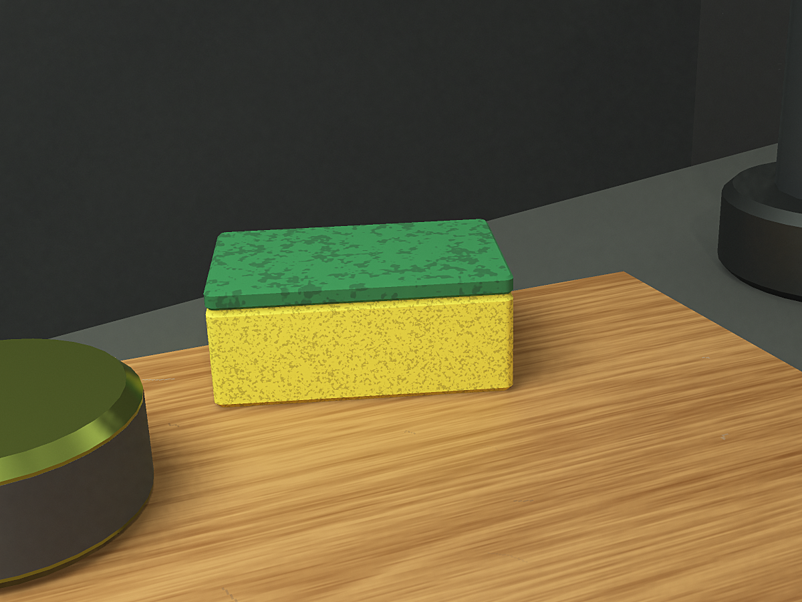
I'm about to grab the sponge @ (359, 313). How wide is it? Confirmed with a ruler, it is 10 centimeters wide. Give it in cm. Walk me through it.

Actual size = 10.0 cm (your figure)
Answer: 10.0 cm
